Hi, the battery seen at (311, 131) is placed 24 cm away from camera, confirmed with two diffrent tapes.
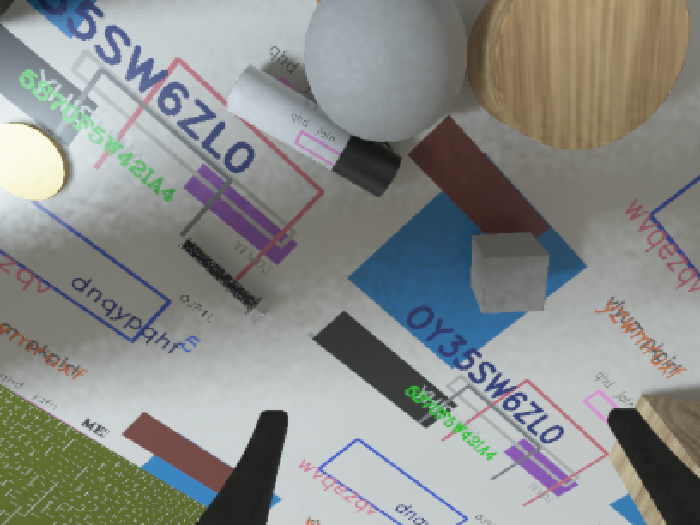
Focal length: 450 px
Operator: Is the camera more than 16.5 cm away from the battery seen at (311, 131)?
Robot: yes
